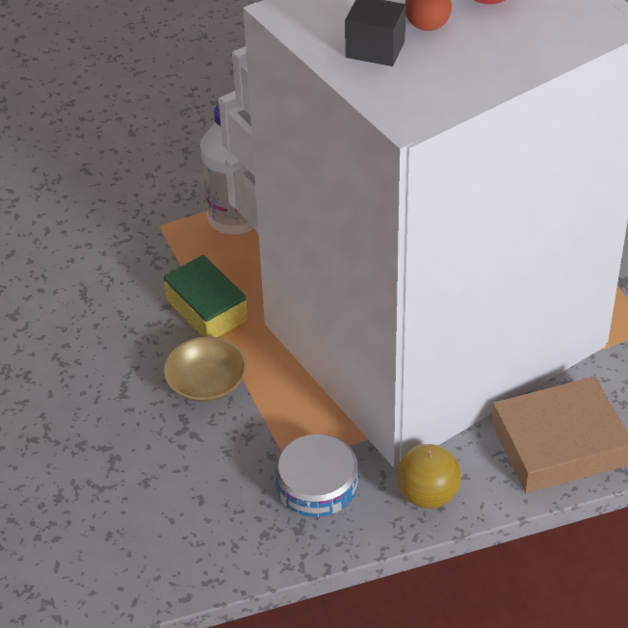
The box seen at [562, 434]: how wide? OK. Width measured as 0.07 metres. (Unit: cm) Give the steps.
Physical size = 7.0 cm, as given
So the width is 7.0 cm.
